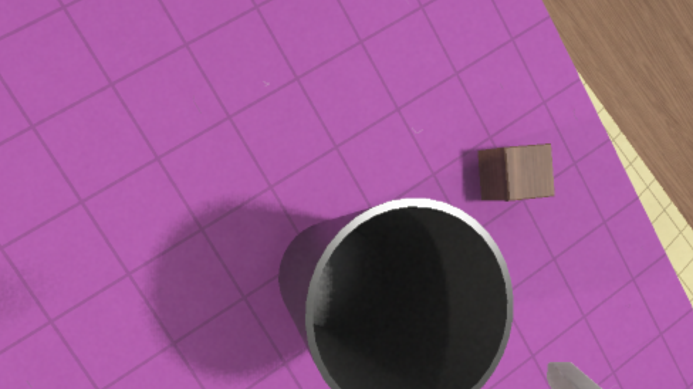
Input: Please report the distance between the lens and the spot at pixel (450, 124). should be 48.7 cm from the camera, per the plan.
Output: 39 cm
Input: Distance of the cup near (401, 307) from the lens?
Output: 34.4 cm
